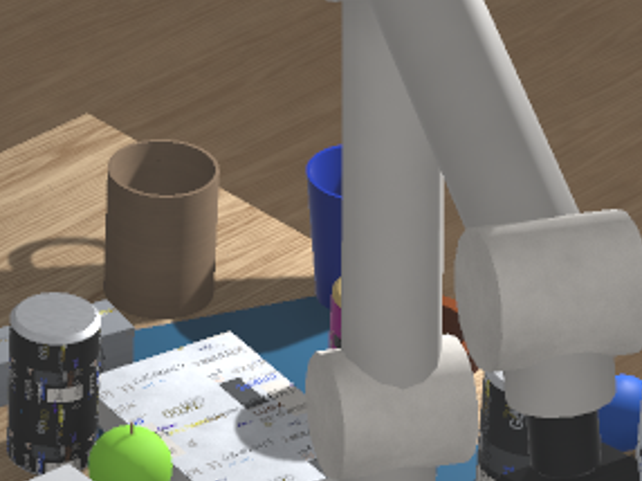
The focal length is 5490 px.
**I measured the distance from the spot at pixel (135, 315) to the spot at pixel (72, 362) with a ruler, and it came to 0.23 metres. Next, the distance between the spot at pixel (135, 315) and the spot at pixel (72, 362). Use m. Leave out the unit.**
0.23

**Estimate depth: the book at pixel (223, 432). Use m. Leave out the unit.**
3.73

